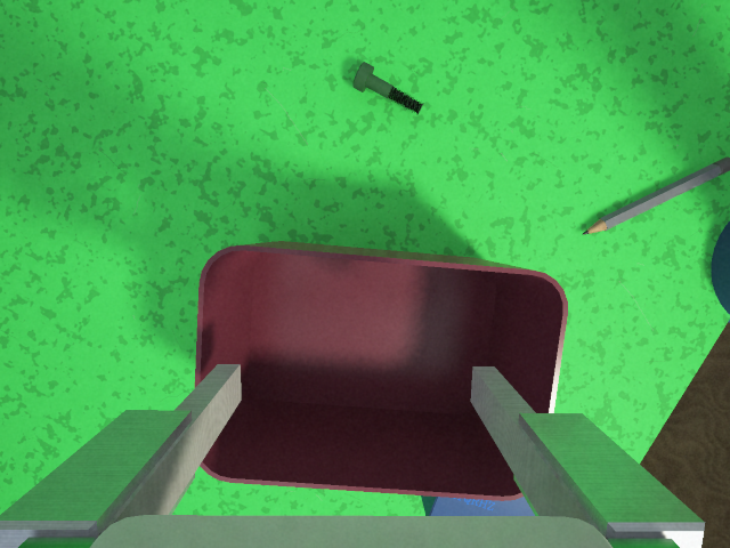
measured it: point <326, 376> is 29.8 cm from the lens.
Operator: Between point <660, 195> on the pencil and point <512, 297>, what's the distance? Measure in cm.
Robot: 13.9 cm
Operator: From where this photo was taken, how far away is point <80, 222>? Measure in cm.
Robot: 28.5 cm
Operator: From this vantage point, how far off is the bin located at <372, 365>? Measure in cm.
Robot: 29.8 cm
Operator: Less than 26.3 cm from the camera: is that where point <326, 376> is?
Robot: No
